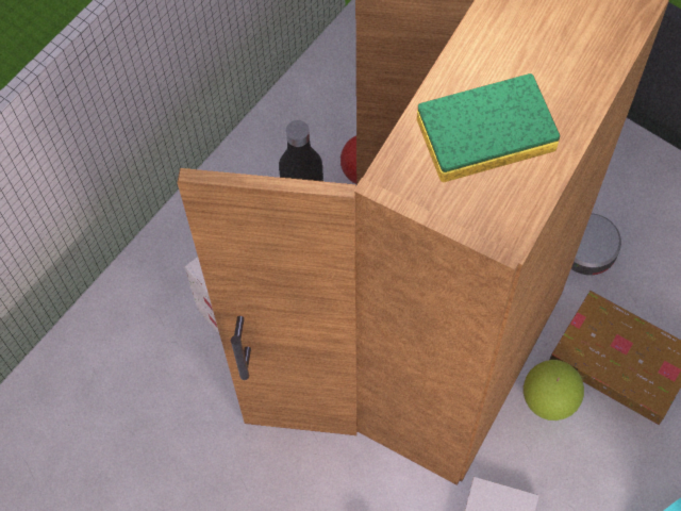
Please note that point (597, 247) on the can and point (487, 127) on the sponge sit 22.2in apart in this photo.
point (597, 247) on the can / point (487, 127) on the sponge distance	22.2in.
